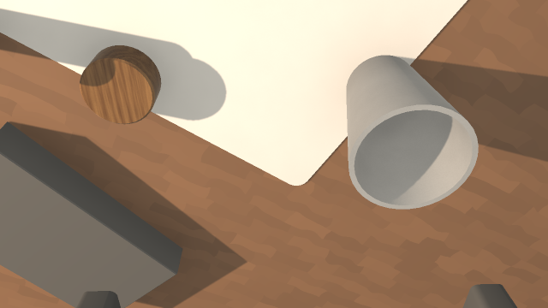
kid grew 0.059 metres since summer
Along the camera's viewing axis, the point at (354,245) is 0.401 metres out.
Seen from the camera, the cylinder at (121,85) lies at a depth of 0.287 metres.
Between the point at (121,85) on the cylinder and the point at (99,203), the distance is 0.112 metres.
